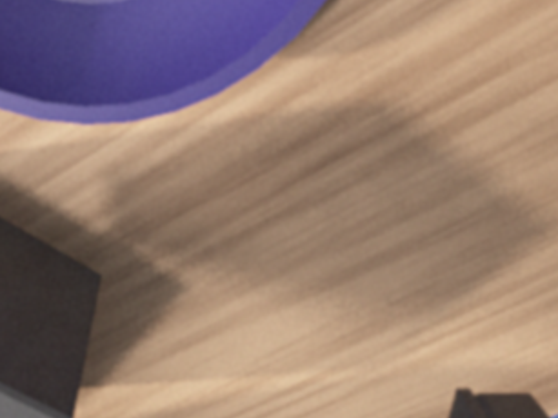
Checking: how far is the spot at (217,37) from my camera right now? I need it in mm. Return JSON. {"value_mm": 106}
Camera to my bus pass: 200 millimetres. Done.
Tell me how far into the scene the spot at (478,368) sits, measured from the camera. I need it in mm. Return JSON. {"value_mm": 160}
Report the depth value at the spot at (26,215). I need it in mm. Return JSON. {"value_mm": 130}
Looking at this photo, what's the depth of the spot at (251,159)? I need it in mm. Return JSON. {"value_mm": 129}
